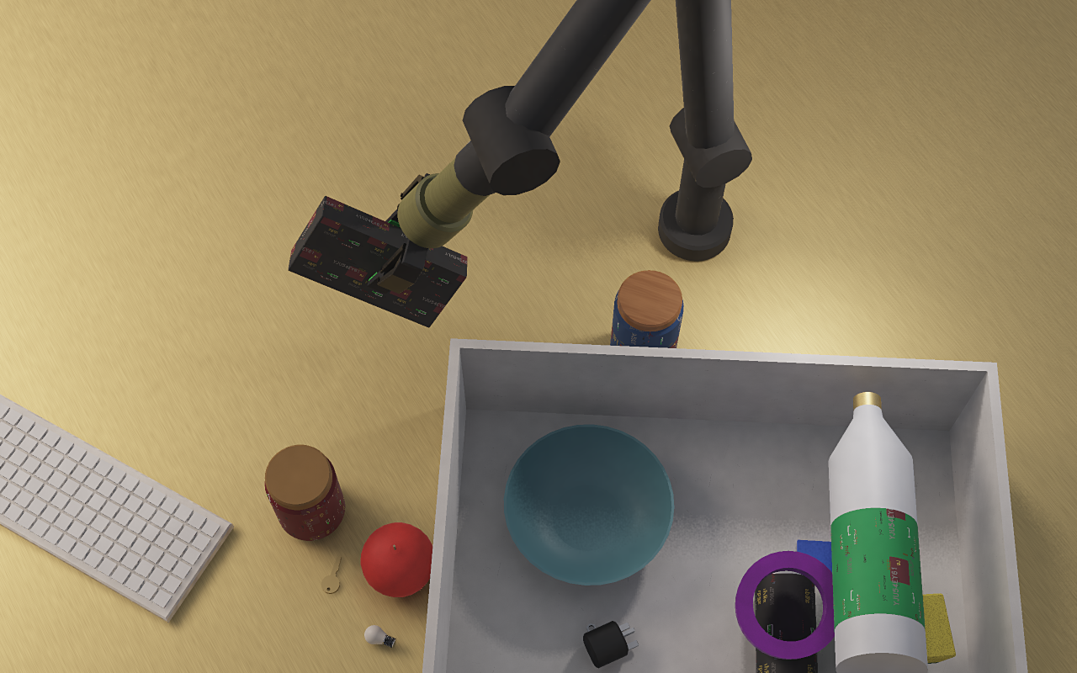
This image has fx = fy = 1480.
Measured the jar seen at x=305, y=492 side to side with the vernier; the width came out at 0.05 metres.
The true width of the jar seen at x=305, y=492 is 0.05 metres.
